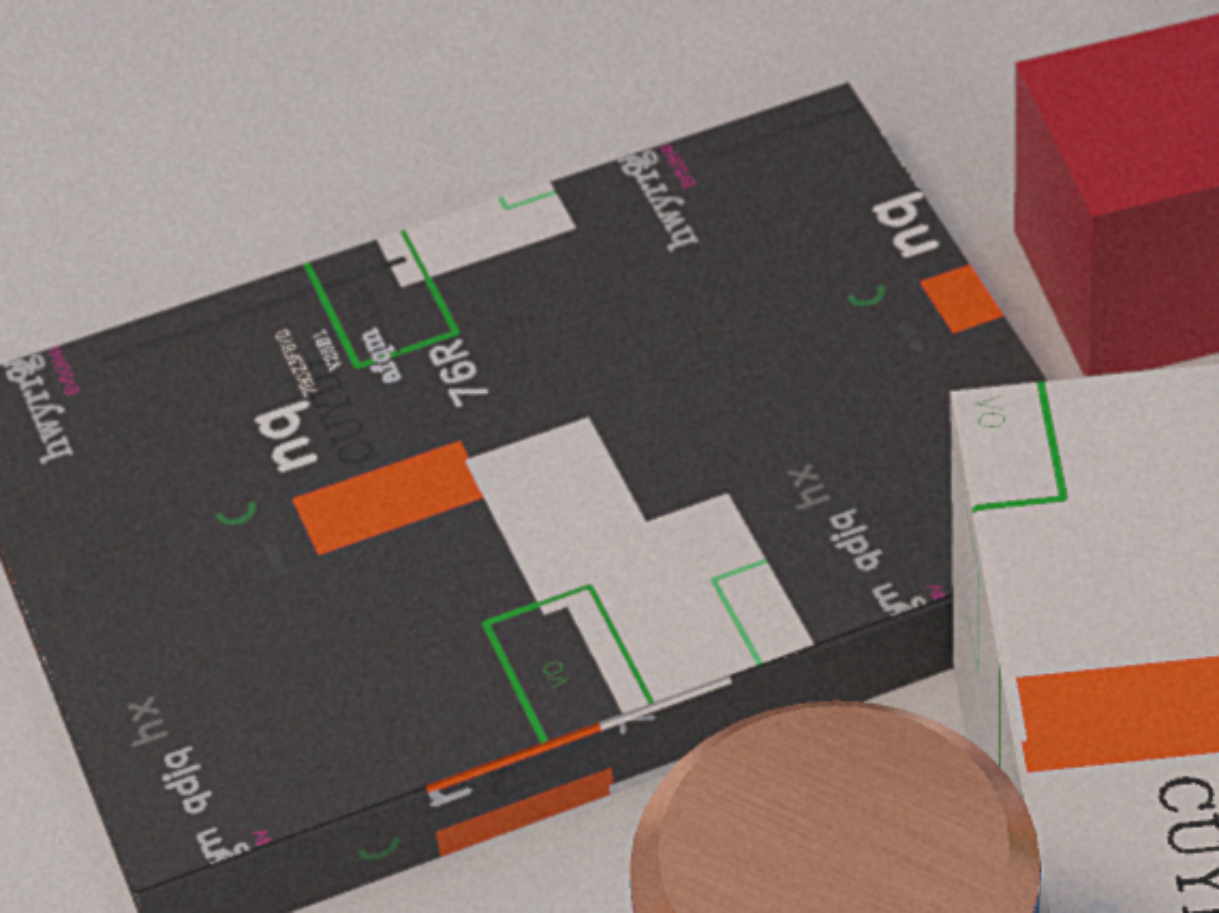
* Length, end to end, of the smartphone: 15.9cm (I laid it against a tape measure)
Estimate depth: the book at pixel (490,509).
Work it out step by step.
Physical span ~ 18.6 cm
Opposite edges: (46, 674), (1005, 320)
Span in pixels = sqrt((1005 - 46)**2 + (674 - 320)**2) = 1022 px
Focal length ~ 3830 px
Depth = focal length * physical span / span in pixels = 3830 * 18.6 / 1022 = 69.7 cm
